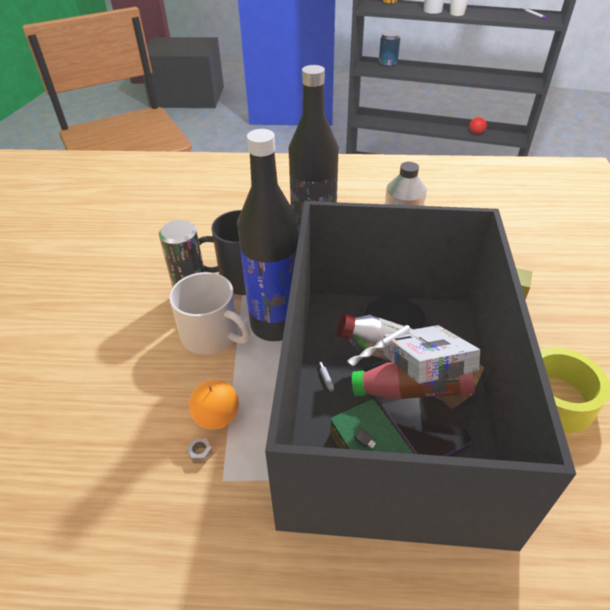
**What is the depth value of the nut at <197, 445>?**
64.3 centimeters

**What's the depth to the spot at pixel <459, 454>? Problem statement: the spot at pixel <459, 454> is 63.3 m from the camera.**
It looks closer to 63.3 centimeters, so I'd double-check that 63.3 m.

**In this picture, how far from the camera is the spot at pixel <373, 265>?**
78.3 centimeters

